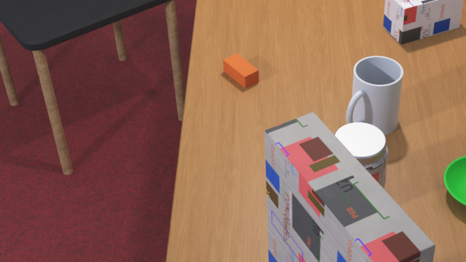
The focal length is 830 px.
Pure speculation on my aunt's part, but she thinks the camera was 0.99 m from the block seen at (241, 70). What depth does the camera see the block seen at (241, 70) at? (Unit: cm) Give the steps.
Physical size: about 3.8 cm
Endpoints: (234, 79), (248, 61)
Size in pixels = sqrt((248 - 234)^2 + (79 - 61)^2) = 23 px
Depth = focal length * physical size / size in pixels = 830 * 3.8 / 23 = 137.1 cm
